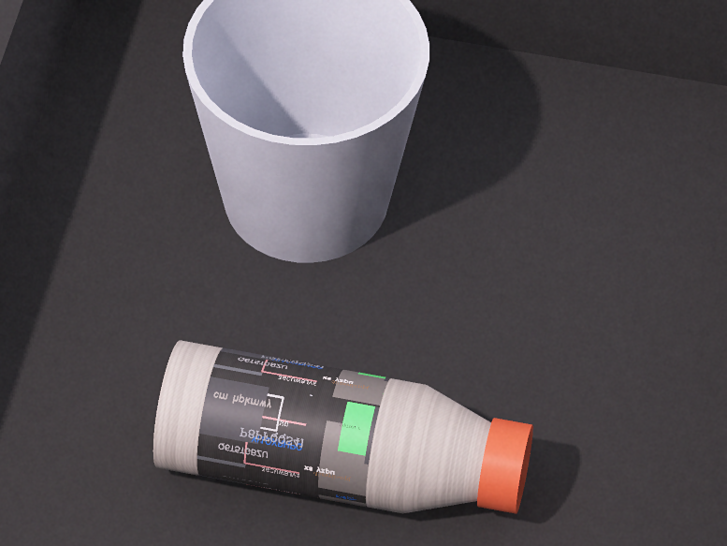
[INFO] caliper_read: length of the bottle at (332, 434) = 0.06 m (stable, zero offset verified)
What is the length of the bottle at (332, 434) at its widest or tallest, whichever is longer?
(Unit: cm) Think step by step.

Physical span ≈ 6.0 cm (as stated)
No estimate is needed, so the answer is 6.0 cm.
